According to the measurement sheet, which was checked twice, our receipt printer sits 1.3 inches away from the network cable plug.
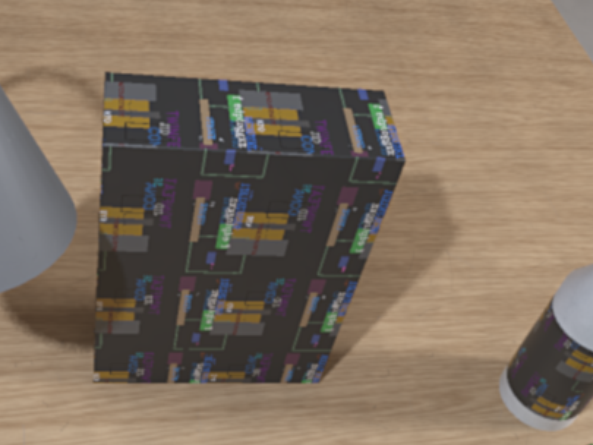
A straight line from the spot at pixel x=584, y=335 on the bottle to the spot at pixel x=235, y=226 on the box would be 9.4 inches long.
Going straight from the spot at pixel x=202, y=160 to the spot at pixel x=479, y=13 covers 25.9 inches.
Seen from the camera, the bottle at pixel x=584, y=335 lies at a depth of 21.8 inches.
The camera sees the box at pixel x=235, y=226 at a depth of 18.9 inches.
